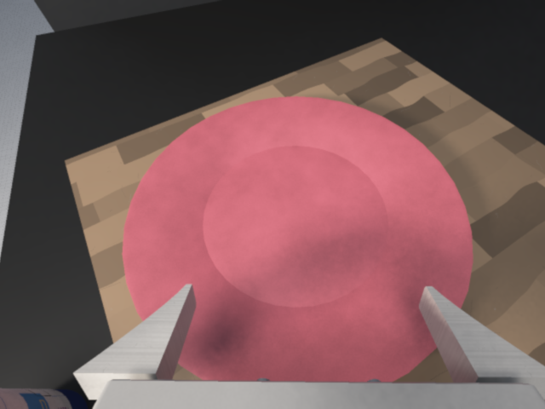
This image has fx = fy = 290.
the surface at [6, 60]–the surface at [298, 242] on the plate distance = 2.07 meters
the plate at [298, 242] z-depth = 0.22 meters
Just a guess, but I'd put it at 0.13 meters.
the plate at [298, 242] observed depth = 0.22 meters
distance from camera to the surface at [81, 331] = 0.2 meters
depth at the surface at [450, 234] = 0.2 meters
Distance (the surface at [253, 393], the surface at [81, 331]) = 0.17 meters
